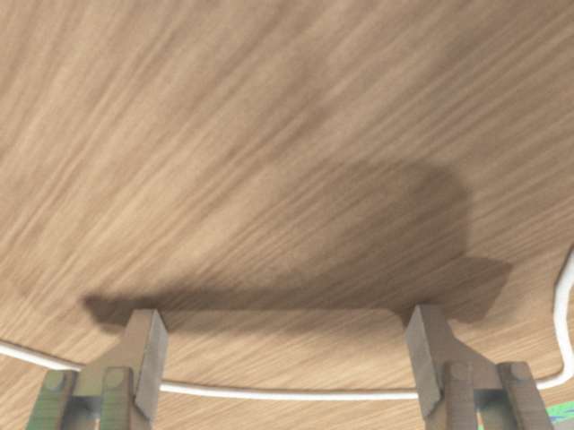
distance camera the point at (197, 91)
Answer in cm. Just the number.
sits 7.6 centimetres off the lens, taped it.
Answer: 7.6
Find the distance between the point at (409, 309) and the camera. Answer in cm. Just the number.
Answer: 13.1
